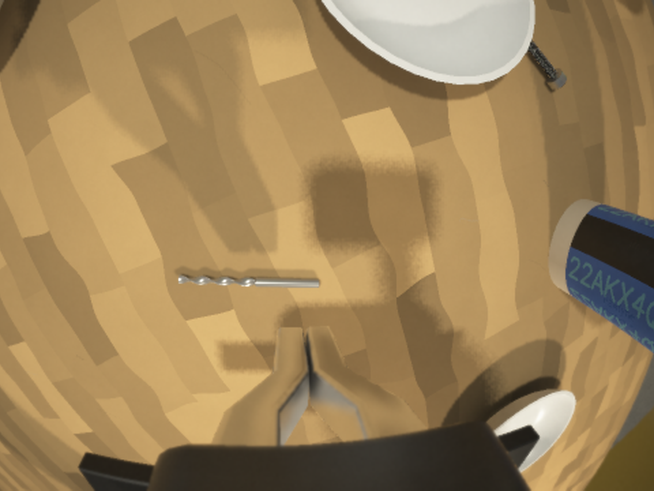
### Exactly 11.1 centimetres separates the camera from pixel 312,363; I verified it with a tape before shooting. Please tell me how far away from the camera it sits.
According to the information above, 11.1 centimetres.

